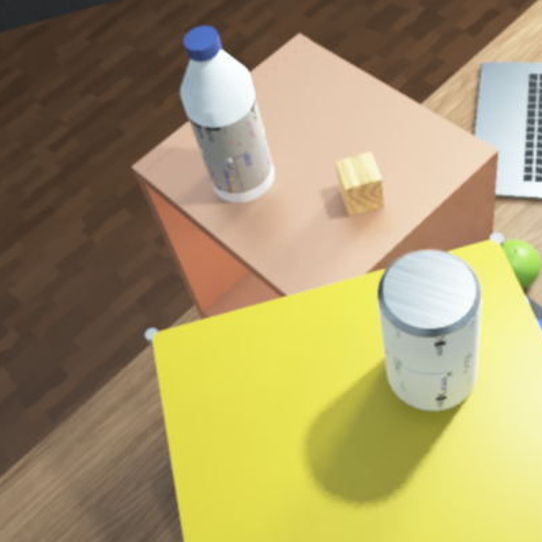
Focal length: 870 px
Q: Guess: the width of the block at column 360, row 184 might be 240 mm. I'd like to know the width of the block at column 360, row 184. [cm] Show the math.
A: Depth ≈ 79.9 cm
Opposite edges: (341, 189), (380, 178)
Span in the image = √((380 - 341)² + (189 - 178)²) = 41 px
Actual span = depth × span in the image / focal length = 79.9 × 41 / 870 = 3.8 cm
